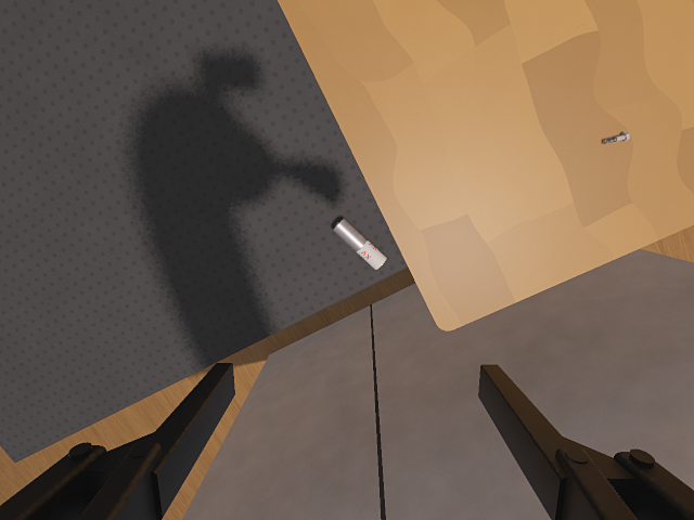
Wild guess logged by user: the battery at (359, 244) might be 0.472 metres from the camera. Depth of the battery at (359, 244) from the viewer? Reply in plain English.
Its depth is about 0.379 metres.

